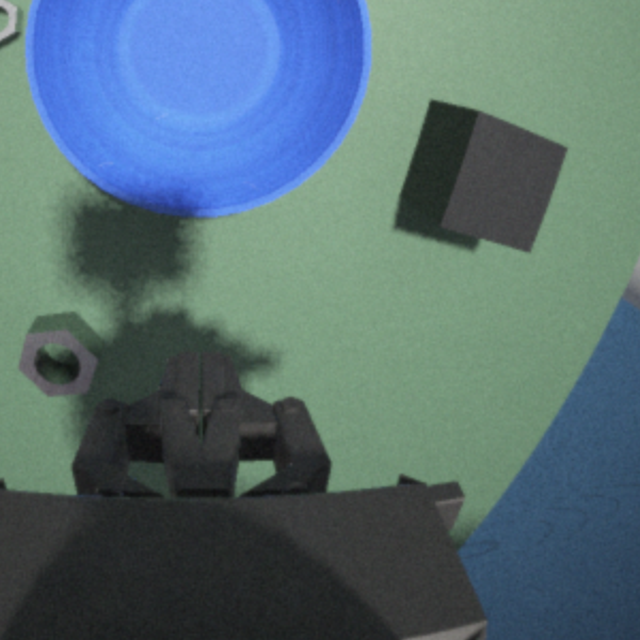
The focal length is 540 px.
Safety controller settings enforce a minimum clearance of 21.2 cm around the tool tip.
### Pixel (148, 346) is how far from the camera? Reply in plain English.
That's 27.5 cm.

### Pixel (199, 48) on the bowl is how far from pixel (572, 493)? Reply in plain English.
Looks like 201.8 cm.

